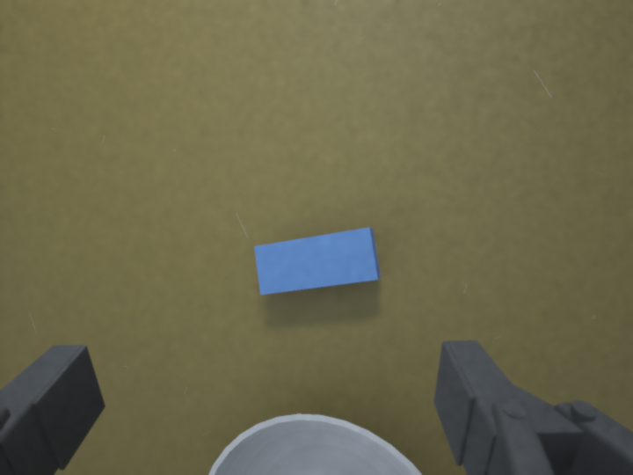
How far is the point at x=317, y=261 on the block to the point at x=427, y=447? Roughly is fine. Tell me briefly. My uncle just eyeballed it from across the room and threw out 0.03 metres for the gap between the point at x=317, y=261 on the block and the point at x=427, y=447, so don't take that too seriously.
Just about 0.12 metres.
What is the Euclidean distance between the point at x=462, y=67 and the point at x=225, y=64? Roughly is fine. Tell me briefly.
Around 0.15 metres, point to point.
